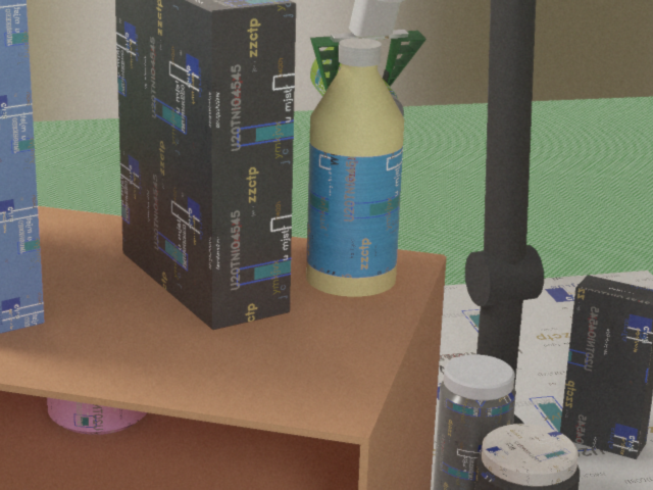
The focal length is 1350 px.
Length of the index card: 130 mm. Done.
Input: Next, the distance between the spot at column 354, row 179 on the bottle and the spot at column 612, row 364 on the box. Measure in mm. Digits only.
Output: 465
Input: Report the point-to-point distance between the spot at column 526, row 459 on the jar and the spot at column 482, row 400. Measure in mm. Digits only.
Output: 80
